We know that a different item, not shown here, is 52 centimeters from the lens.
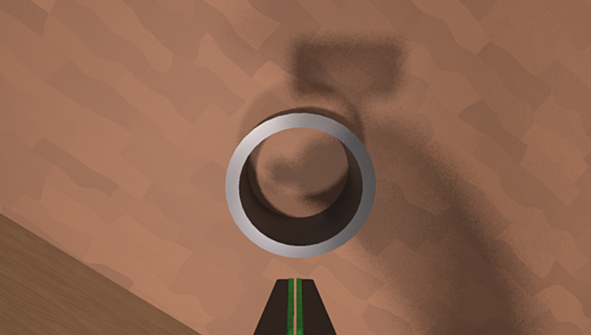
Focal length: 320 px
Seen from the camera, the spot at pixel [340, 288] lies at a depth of 26.5 centimeters.
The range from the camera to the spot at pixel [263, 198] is 24.5 centimeters.
